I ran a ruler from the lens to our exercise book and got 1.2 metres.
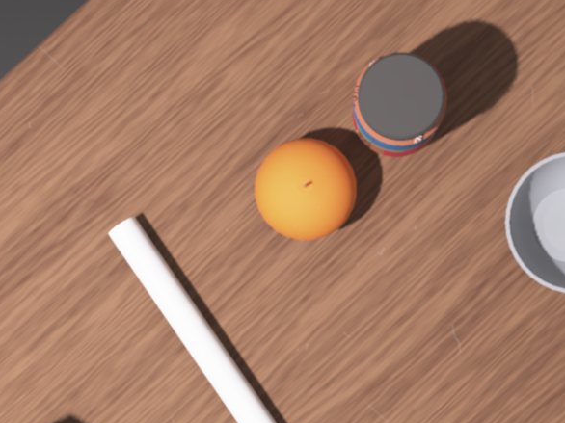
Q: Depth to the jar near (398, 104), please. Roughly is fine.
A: 1.3 metres or so.
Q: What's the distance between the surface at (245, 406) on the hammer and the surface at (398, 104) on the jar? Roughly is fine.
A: Straight line: 0.3 metres.
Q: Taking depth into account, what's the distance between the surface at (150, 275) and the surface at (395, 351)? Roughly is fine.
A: Roughly 0.2 metres.
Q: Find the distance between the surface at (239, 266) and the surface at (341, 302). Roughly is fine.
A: My estimate is 0.1 metres.
